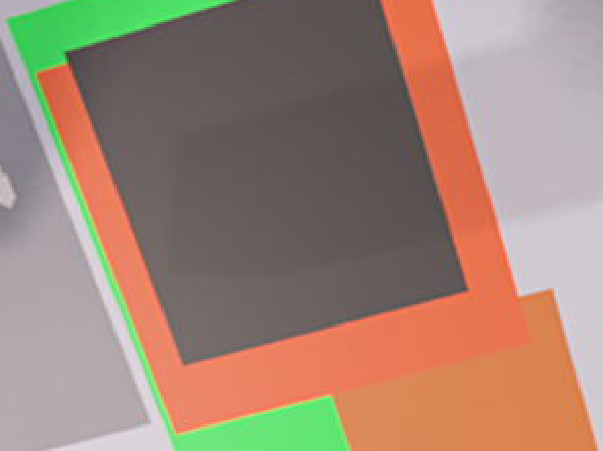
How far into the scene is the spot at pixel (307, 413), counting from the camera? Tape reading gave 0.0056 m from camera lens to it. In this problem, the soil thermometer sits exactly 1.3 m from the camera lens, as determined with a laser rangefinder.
I think there's been a mix-up: it looks like 0.135 m, not 0.0056 m.
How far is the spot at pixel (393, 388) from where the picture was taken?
0.134 m
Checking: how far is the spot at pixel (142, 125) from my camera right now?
0.126 m
